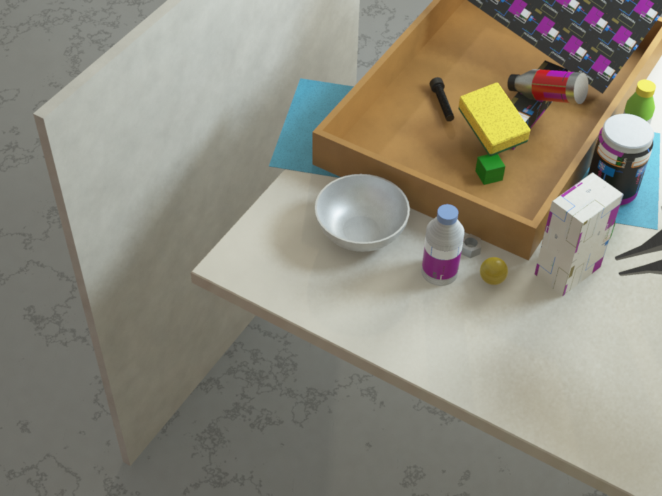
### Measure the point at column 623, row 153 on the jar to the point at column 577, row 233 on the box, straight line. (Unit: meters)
I get 0.2m.

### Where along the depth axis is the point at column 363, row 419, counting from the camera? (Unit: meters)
Close to 2.5m.

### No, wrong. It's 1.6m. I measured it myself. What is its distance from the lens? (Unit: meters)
That's 1.6m.

